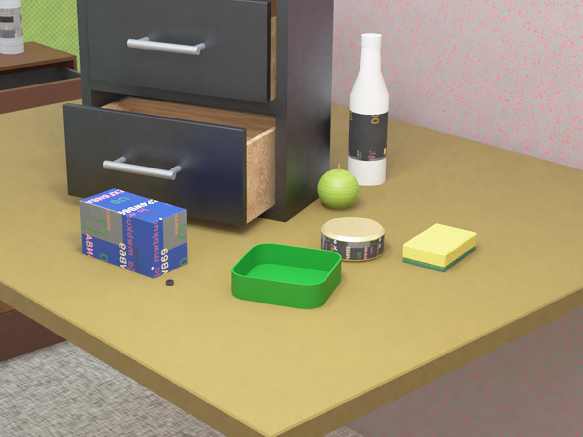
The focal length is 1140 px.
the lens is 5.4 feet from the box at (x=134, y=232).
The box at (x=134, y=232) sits 5.4 feet from the camera.
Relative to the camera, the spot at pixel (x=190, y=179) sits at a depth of 5.9 feet.
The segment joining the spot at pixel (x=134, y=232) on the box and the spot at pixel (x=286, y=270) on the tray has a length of 0.7 feet.
